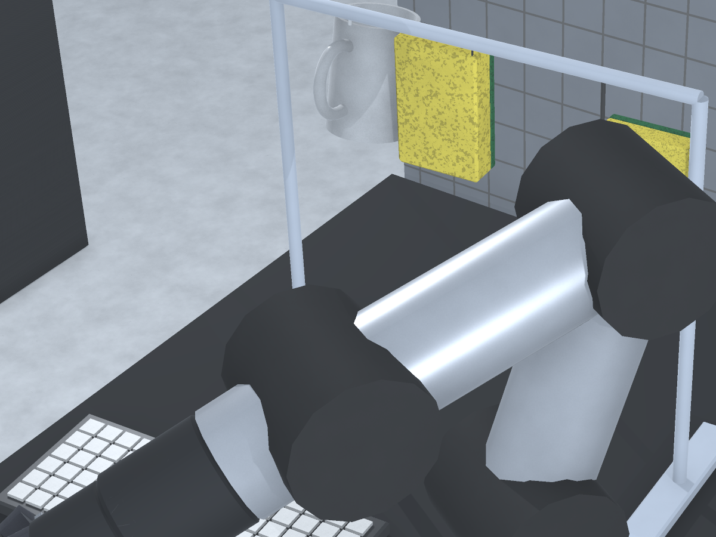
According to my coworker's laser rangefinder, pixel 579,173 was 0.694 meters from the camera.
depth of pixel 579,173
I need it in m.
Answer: 0.694 meters
